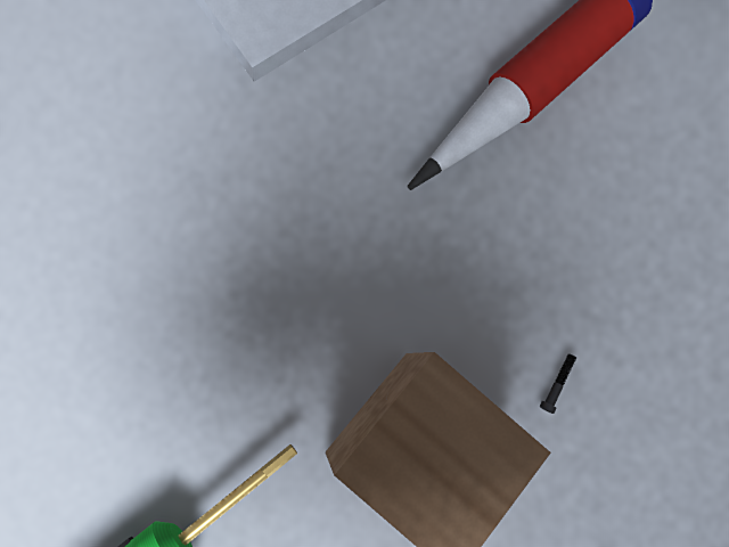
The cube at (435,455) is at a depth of 148 millimeters.
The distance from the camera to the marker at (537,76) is 185 millimeters.
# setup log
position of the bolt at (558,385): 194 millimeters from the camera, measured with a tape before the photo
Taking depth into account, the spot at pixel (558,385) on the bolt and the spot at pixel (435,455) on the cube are 60 millimeters apart.
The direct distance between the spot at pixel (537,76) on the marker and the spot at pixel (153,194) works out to 121 millimeters.
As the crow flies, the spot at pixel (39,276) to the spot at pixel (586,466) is 174 millimeters.
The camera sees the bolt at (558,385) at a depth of 194 millimeters.
